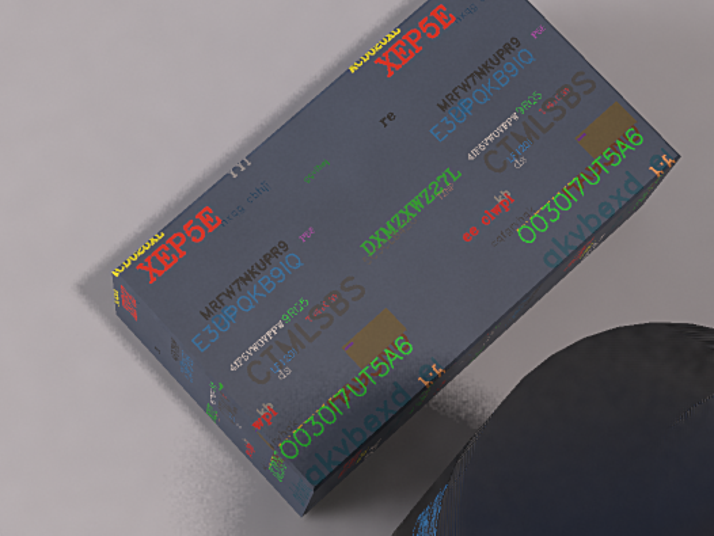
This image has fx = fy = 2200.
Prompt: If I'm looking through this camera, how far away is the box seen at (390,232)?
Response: about 0.539 metres

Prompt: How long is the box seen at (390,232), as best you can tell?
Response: about 0.132 metres

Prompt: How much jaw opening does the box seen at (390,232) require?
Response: about 0.074 metres

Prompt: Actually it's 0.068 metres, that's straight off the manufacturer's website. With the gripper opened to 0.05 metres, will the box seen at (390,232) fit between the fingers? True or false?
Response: false

